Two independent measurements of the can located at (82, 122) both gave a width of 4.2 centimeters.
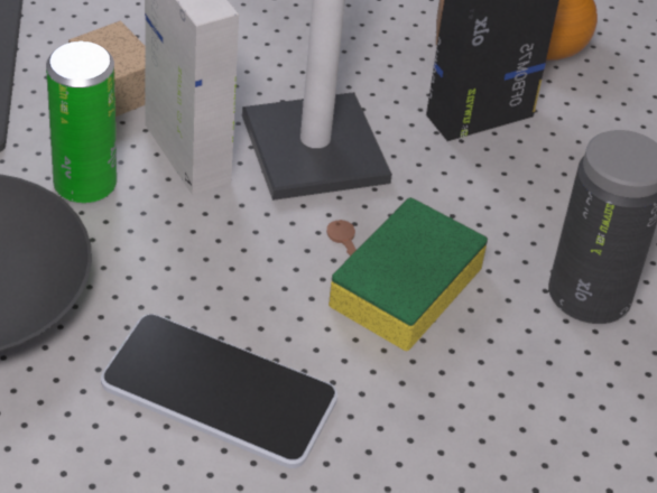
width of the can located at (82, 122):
4.2 centimeters
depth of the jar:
87.1 centimeters
